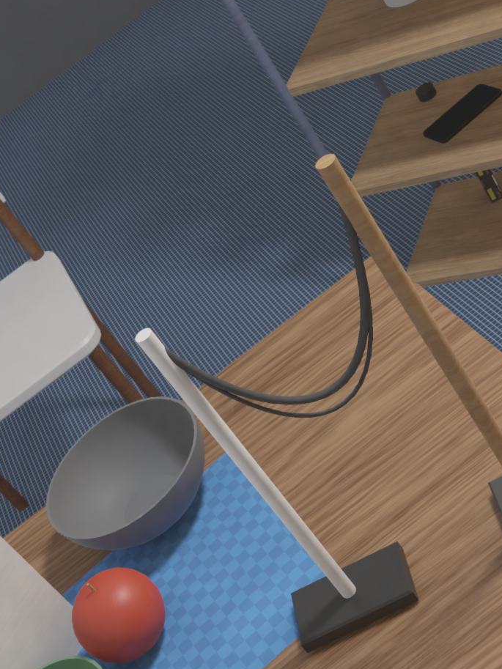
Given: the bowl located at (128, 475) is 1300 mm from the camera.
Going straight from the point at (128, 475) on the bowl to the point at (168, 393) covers 1460 mm.
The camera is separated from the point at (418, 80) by 3165 mm.
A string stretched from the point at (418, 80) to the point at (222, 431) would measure 2414 mm.
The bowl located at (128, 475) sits 1300 mm from the camera.
